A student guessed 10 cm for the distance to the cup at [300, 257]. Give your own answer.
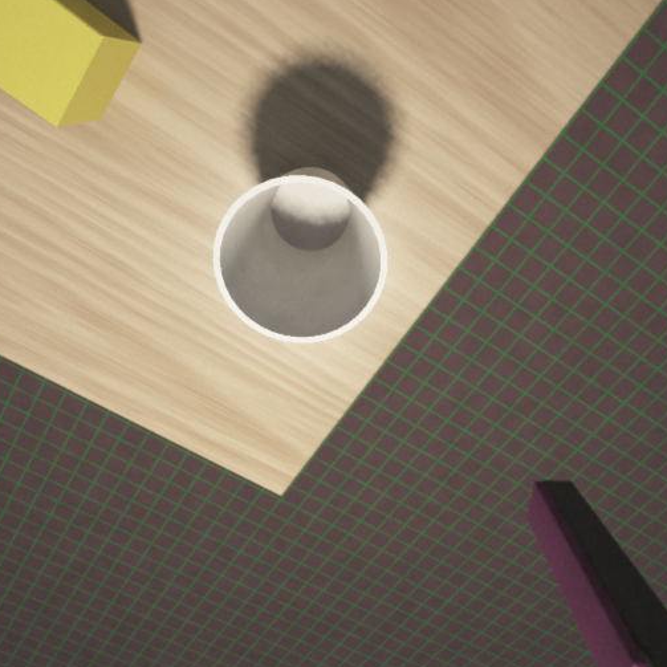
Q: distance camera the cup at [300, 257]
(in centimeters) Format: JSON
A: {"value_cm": 35}
